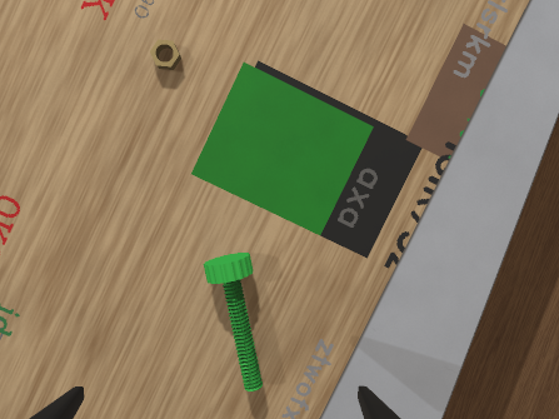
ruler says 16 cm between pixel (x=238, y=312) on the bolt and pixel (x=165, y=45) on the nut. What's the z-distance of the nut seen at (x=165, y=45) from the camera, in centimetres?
About 24 cm.
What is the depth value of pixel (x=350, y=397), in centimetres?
About 27 cm.
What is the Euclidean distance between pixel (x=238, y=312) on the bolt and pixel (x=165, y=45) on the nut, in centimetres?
16 cm.
